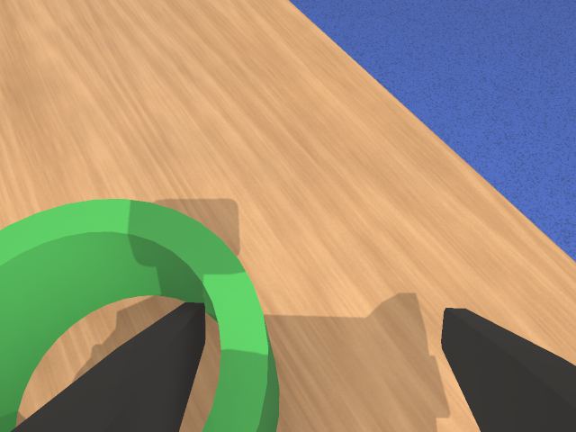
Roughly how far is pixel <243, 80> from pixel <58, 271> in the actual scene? around 135 mm
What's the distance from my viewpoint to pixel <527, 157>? around 1129 mm
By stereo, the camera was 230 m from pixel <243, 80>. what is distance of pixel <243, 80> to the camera That 230 m doesn't fit this picture. I'd estimate 233 mm.
